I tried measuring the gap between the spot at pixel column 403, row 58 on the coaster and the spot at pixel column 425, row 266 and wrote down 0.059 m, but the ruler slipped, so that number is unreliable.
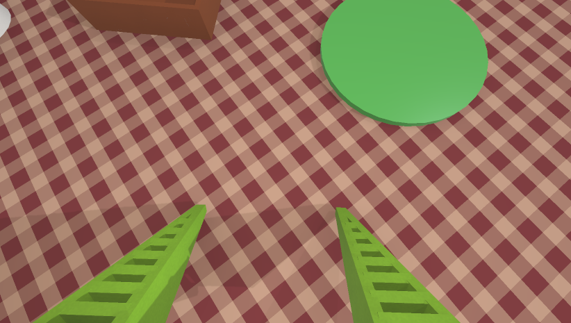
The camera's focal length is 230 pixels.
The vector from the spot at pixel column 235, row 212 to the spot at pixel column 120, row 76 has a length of 0.107 m.
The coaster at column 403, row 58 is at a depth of 0.134 m.
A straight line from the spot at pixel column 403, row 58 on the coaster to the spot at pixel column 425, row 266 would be 0.111 m long.
